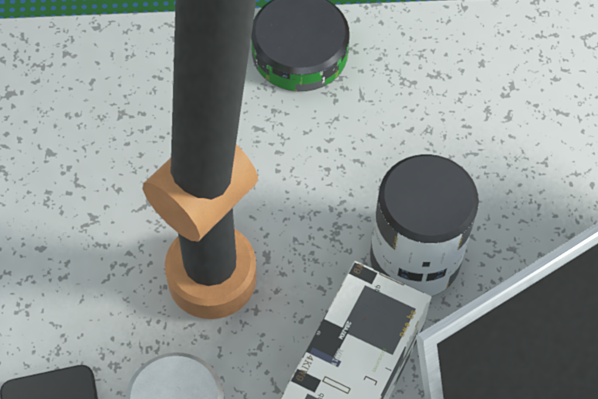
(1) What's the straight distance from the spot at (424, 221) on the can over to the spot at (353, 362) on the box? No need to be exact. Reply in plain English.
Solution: Straight-line distance, the spot at (424, 221) on the can to the spot at (353, 362) on the box: 11 cm.
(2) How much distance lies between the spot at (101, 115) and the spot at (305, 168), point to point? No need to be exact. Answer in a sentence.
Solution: The vector from the spot at (101, 115) to the spot at (305, 168) has a length of 18 cm.
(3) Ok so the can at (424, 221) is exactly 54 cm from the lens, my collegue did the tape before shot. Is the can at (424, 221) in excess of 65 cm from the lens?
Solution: Nope.
